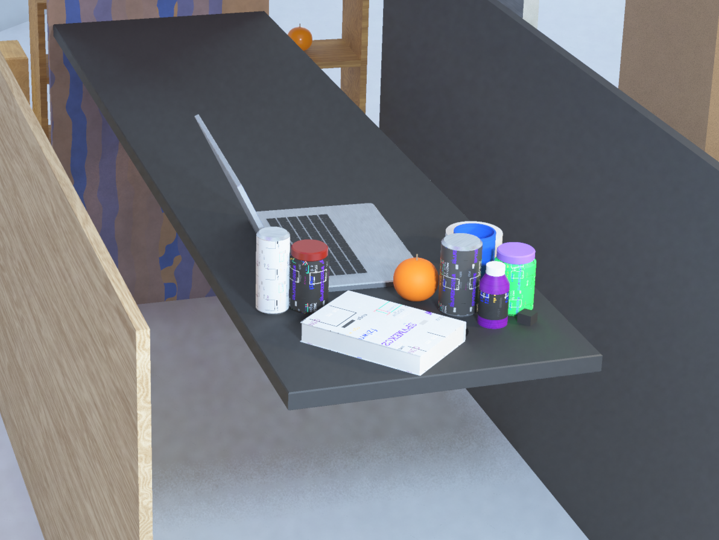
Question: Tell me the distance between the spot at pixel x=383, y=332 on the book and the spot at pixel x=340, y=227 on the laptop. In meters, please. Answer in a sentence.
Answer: A straight line from the spot at pixel x=383, y=332 on the book to the spot at pixel x=340, y=227 on the laptop would be 0.48 m long.

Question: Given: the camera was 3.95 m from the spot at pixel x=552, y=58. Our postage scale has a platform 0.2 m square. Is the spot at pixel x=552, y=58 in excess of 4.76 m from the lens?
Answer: no

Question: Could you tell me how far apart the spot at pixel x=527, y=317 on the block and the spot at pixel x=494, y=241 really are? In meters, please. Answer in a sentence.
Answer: The straight-line distance between the spot at pixel x=527, y=317 on the block and the spot at pixel x=494, y=241 is 0.14 m.

